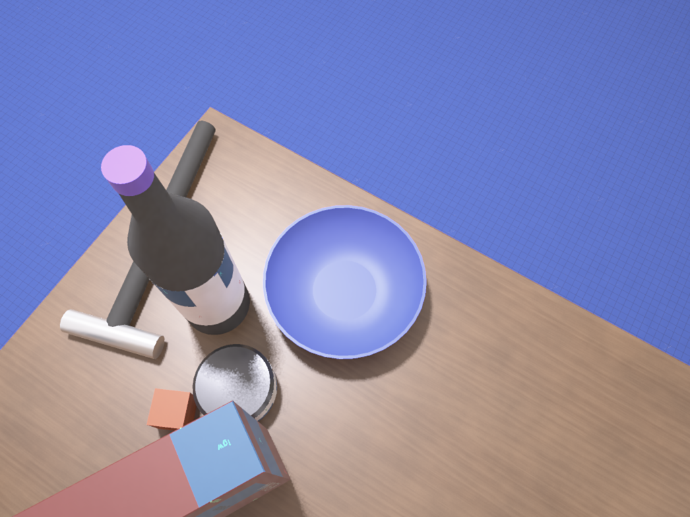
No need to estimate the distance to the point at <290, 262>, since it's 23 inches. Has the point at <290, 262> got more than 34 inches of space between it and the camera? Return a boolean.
False
